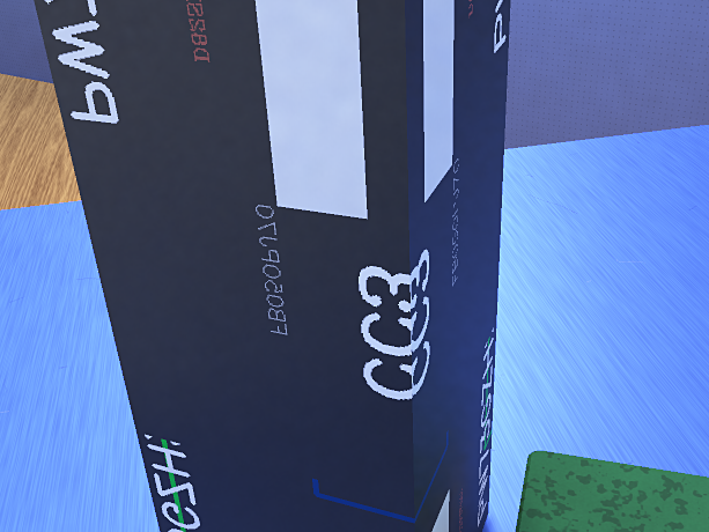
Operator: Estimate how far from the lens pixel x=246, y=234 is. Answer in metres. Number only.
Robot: 0.153
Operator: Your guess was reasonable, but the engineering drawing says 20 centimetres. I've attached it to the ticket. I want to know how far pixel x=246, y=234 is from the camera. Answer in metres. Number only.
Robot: 0.2
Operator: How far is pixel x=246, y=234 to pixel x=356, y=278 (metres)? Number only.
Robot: 0.029
